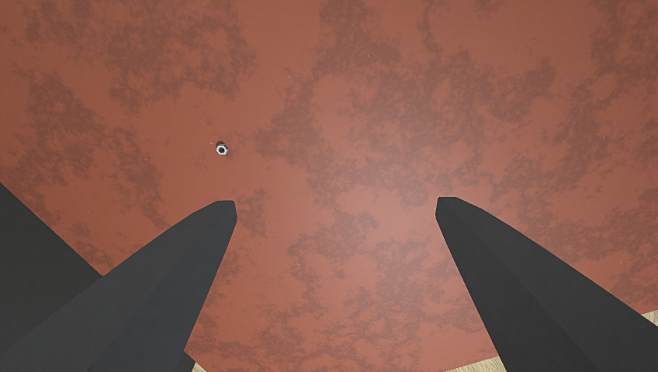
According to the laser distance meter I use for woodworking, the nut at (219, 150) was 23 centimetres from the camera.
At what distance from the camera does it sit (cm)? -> 23 centimetres
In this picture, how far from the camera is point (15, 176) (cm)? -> 24.4 centimetres
